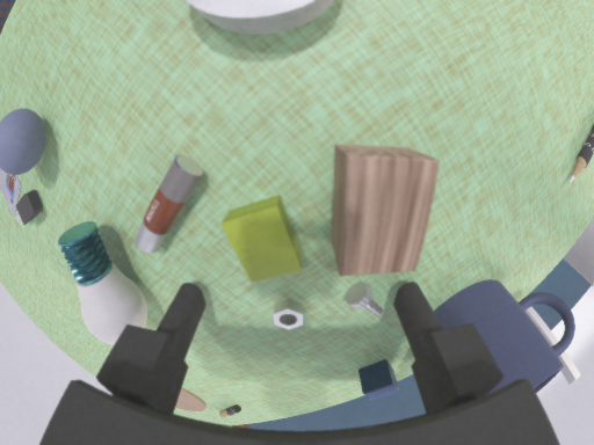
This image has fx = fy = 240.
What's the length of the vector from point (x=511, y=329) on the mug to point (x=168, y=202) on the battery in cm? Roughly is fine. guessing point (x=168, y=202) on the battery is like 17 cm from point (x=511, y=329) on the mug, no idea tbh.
Roughly 19 cm
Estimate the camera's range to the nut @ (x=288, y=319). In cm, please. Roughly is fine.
Roughly 13 cm
